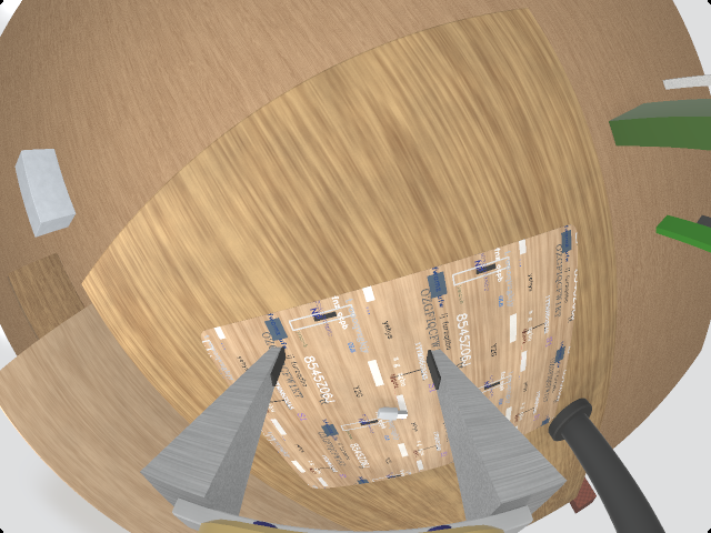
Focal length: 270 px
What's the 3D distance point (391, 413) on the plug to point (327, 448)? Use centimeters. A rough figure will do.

12 centimetres

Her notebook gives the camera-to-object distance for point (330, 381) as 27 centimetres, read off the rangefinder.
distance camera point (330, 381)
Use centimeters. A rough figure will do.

27 centimetres

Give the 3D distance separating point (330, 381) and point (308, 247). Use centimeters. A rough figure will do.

14 centimetres

